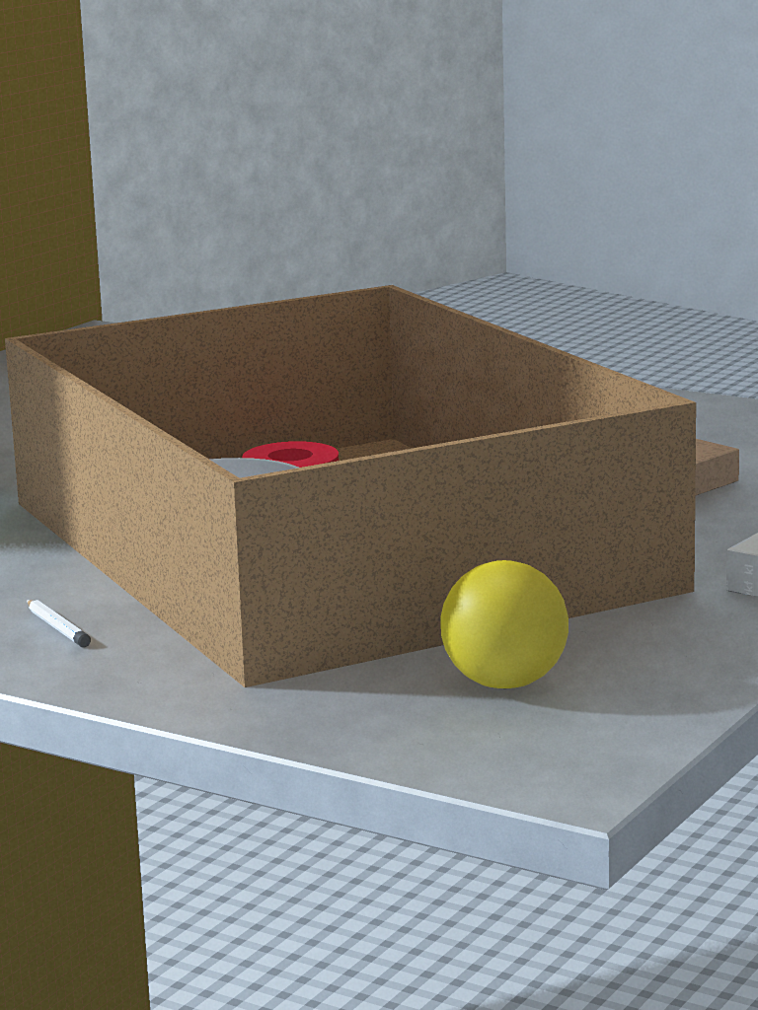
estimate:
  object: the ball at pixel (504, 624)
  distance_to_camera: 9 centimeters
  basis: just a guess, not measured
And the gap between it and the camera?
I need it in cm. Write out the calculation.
Actual size ~ 6.9 cm
Endpoints: (441, 624), (568, 624)
Apparent size = 568 - 441 = 127 px
Focal length ~ 2320 px
Depth = focal length * actual size / apparent size = 2320 * 6.9 / 127 = 126.0 cm
